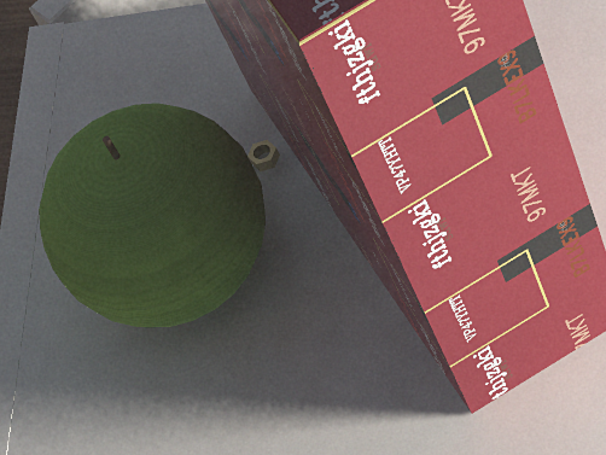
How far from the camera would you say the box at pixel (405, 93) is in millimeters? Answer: 647
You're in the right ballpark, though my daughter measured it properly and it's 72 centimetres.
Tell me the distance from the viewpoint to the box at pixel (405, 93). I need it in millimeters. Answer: 720
